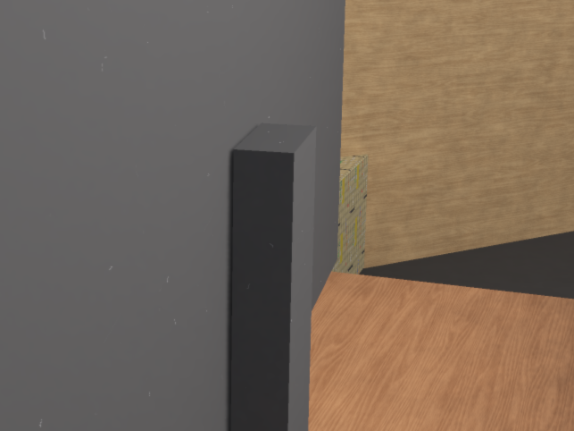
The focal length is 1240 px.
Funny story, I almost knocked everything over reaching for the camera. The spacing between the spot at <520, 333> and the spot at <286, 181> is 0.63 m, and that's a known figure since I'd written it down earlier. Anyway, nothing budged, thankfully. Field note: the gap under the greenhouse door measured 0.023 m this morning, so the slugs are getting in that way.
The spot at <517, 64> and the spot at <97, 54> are 3.752 m apart.
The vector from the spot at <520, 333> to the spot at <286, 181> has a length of 0.63 m.
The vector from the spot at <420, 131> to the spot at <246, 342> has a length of 3.352 m.
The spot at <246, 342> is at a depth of 0.522 m.
